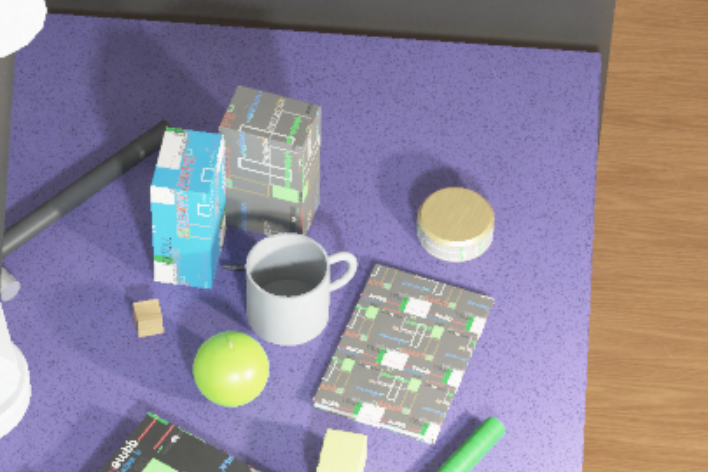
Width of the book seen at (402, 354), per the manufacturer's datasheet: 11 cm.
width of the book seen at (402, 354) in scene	11 cm
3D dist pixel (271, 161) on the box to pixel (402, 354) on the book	20 cm
